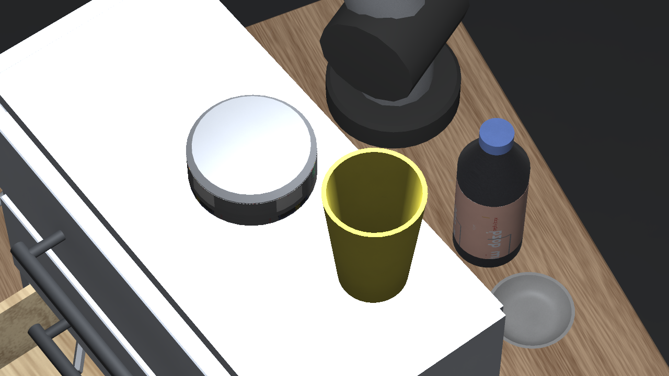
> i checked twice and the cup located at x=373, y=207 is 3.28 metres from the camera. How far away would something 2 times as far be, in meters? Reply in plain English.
That would be 6.56 metres.
